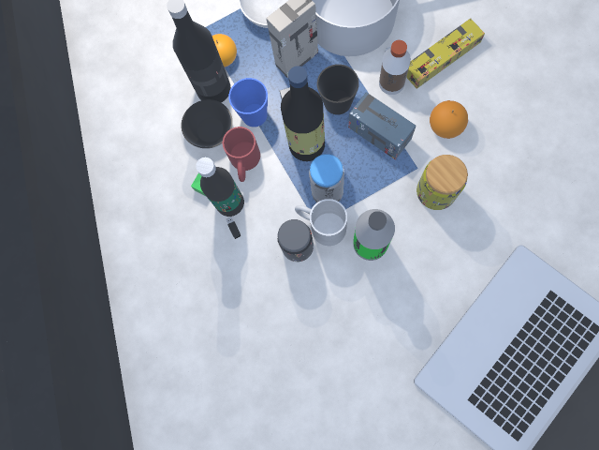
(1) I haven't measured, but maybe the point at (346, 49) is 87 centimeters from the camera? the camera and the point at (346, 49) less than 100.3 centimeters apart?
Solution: no
